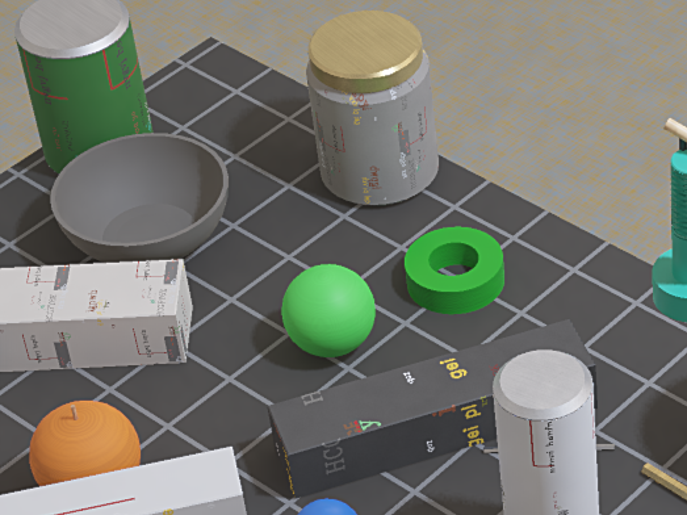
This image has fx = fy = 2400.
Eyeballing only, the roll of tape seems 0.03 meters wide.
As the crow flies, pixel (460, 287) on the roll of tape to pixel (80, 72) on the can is 0.29 meters.
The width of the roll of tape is 0.06 meters.
